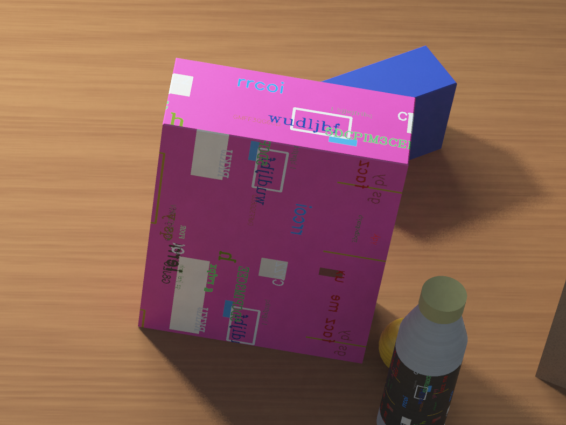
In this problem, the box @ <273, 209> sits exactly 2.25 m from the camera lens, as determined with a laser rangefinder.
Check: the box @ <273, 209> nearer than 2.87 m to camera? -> yes
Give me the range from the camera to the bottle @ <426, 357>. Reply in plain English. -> The depth is 2.24 m.
